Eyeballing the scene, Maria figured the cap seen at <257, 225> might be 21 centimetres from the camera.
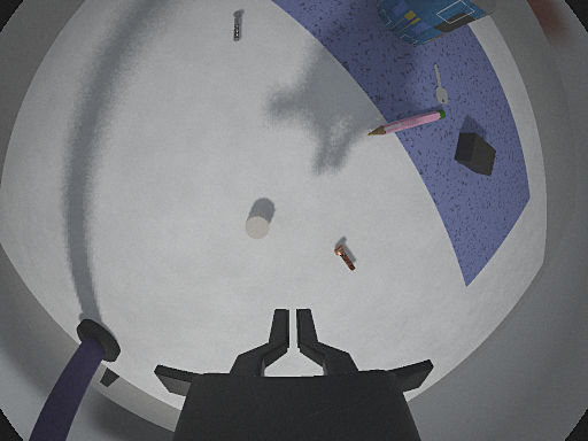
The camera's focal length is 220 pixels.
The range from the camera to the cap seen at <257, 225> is 18.9 centimetres.
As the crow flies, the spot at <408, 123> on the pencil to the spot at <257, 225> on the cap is 17.5 centimetres.
